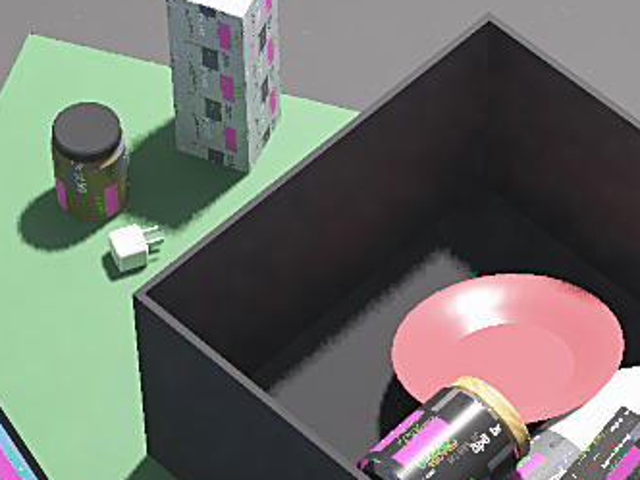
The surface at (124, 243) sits 3.01 metres from the camera.
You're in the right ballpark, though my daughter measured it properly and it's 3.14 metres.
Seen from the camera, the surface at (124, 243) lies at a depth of 3.14 metres.
